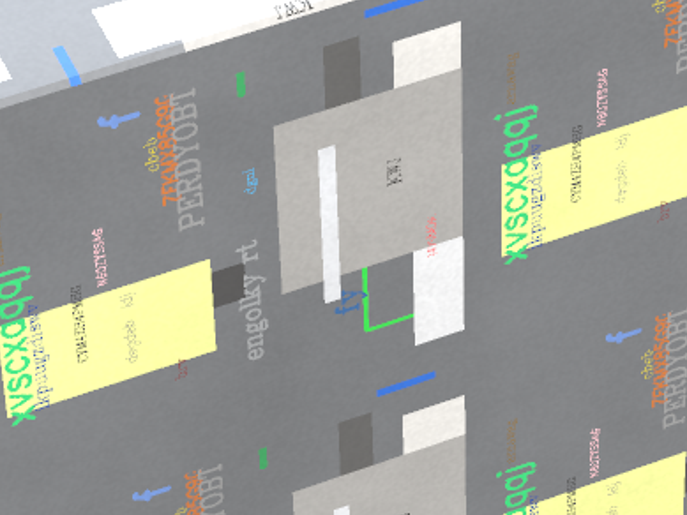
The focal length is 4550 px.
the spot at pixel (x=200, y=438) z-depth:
61.2 centimeters.
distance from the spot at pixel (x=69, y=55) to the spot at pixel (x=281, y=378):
6.9 centimeters.
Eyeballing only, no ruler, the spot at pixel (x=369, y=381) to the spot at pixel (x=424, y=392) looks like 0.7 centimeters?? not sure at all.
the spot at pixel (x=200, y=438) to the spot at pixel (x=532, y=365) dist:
5 centimeters.
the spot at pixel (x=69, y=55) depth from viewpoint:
56 centimeters.
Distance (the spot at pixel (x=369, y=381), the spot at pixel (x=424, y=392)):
1 centimeter.
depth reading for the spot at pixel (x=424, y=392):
62.4 centimeters.
